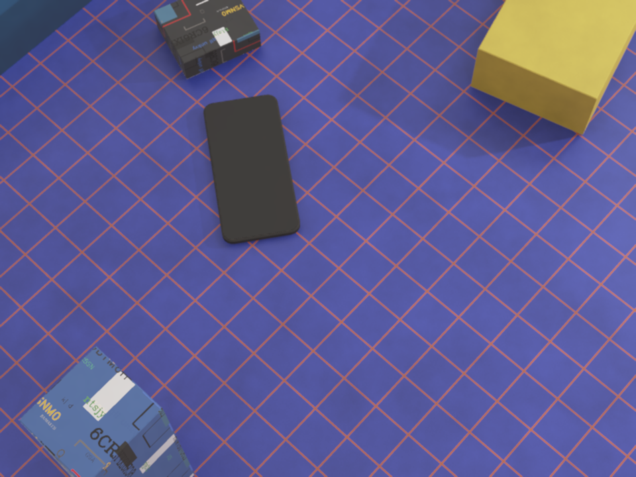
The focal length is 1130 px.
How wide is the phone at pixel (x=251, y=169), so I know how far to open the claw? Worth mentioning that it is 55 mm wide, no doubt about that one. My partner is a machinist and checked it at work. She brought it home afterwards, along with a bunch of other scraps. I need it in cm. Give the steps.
True size = 5.5 cm (given)
So the width is 5.5 cm.
